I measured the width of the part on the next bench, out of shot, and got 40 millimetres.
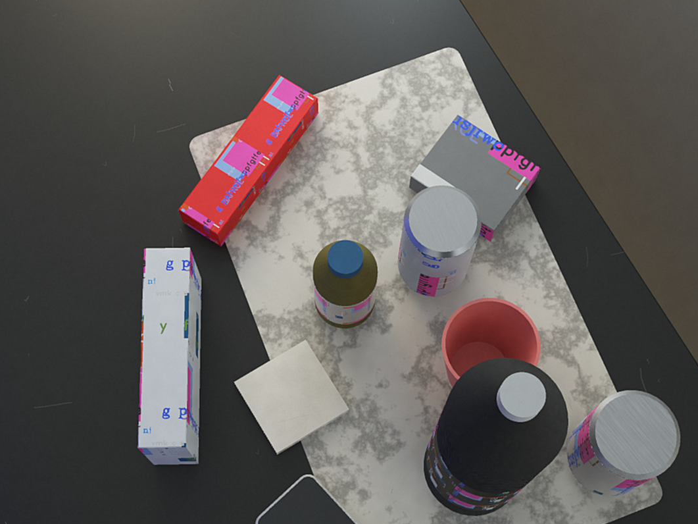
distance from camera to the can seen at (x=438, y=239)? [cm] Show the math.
Physical size ≈ 6.2 cm
Edges: (402, 231), (473, 249)
Size in pixels = √((473 − 402)² + (249 − 231)²) = 73 px
Focal length ≈ 1200 px
Depth = focal length × physical size ÷ size in pixels = 1200 × 6.2 ÷ 73 = 101.9 cm
